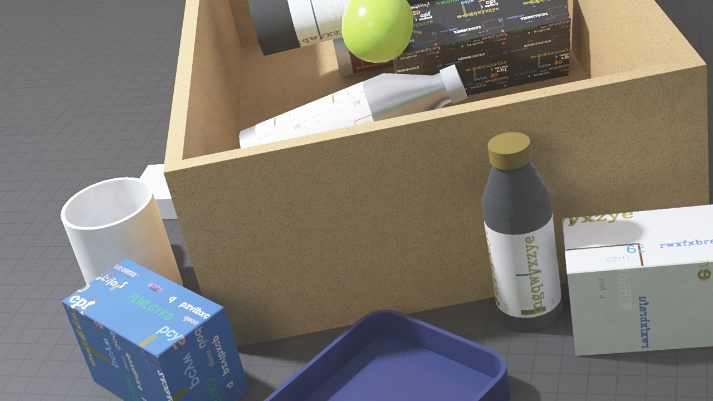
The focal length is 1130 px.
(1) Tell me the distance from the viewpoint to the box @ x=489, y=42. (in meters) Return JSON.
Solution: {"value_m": 1.129}
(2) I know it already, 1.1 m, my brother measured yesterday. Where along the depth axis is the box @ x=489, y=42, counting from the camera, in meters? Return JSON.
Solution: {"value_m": 1.1}
